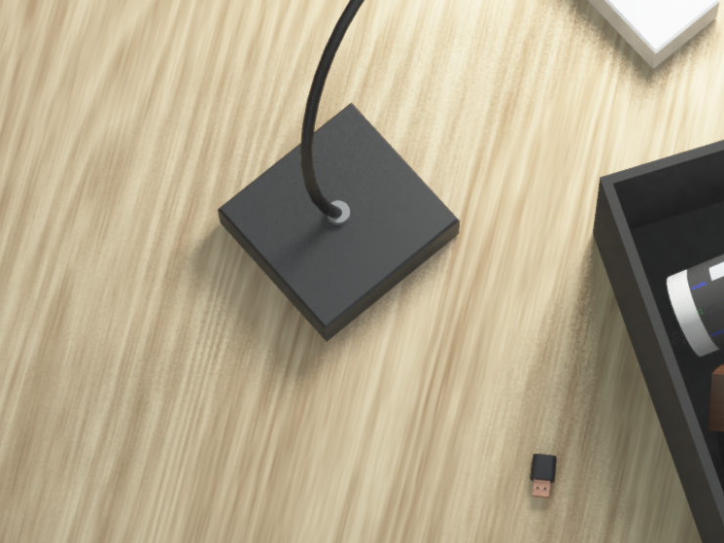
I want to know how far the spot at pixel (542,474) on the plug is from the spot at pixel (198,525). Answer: 0.8 ft or so.
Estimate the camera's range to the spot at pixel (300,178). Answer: Roughly 8 ft.
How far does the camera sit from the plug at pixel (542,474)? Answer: Depth: 7.8 ft.
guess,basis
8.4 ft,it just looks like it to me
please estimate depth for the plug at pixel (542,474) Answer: It's 7.8 ft away.
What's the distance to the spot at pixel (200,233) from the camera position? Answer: 8.1 ft or so.
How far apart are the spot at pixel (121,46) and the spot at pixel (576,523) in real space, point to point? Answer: About 1.6 ft.
